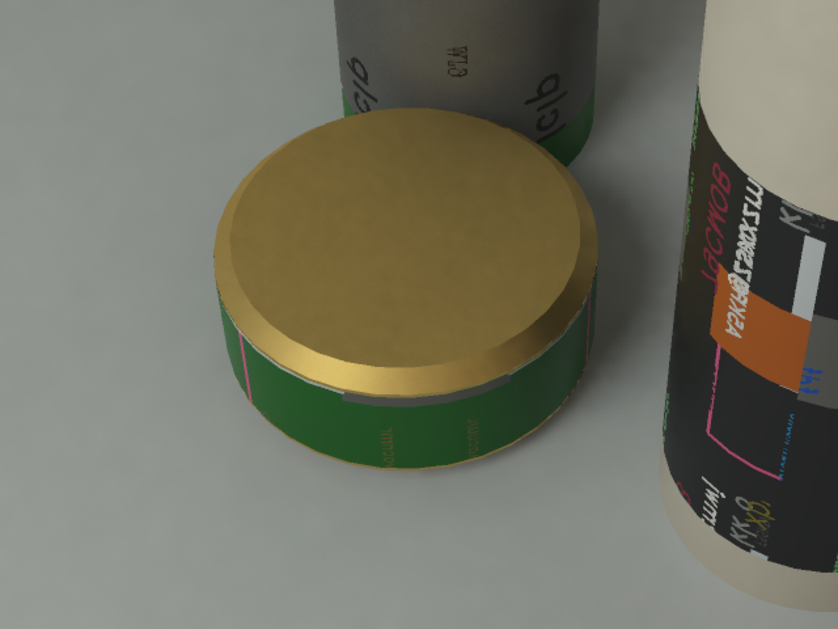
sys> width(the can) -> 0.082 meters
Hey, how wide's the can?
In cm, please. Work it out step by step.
Physical size = 8.2 cm (given)
No estimate is needed, so the answer is 8.2 cm.
